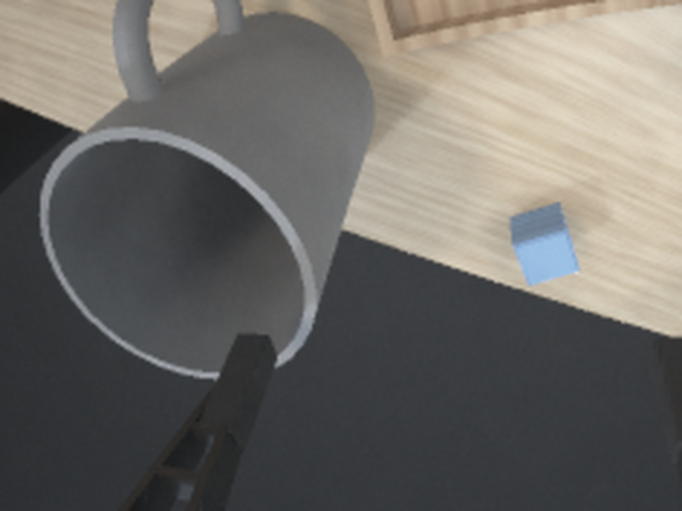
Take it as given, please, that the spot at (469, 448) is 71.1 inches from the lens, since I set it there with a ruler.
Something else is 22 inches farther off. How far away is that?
93.1 inches
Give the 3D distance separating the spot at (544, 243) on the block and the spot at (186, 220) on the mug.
5.8 inches
